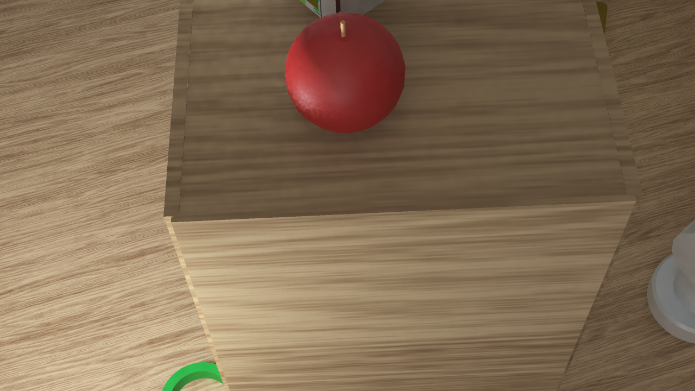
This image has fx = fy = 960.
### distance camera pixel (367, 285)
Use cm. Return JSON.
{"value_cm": 58.9}

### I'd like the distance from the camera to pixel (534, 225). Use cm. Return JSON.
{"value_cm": 53.5}

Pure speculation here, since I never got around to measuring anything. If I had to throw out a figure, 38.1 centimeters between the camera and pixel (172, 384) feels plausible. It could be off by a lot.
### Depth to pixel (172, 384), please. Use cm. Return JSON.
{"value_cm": 121}

